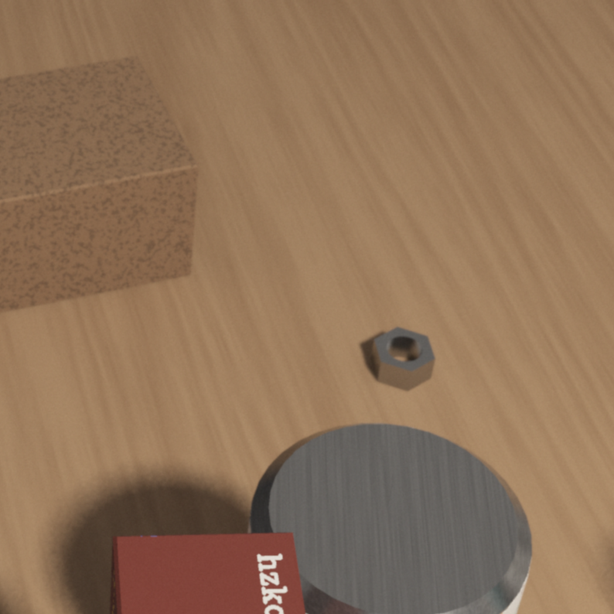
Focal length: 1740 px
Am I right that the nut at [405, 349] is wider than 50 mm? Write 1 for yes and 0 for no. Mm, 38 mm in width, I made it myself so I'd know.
0
